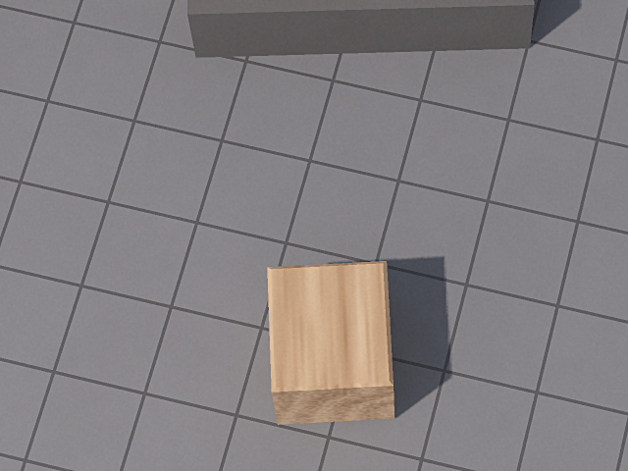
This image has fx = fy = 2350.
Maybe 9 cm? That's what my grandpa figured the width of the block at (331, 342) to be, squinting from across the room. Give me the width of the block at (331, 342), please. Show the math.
Distance from the camera ~ 64.0 cm
Opposite edges: (270, 346), (390, 339)
Size in the image = sqrt((390 - 270)**2 + (346 - 339)**2) = 120 px
Physical size = distance from the camera * size in the image / focal length = 64.0 * 120 / 2350 = 3.3 cm
